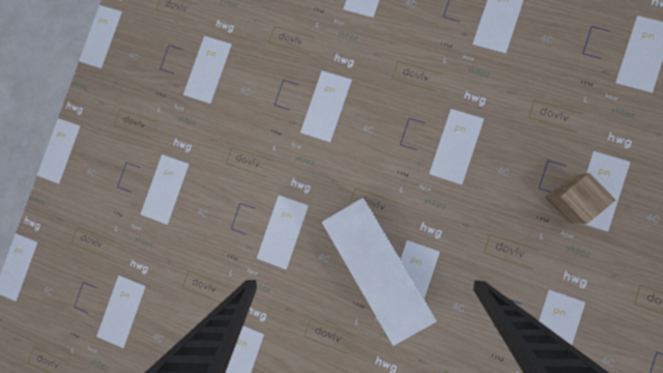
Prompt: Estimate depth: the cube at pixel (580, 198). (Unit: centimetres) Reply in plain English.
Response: Roughly 35.8 centimetres from the viewpoint.

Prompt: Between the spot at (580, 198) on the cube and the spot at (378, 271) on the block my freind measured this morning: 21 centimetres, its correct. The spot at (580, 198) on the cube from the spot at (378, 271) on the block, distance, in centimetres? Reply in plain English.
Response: Using the given value, 21 centimetres.

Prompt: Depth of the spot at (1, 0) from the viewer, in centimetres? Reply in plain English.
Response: 122.2 centimetres from the camera.

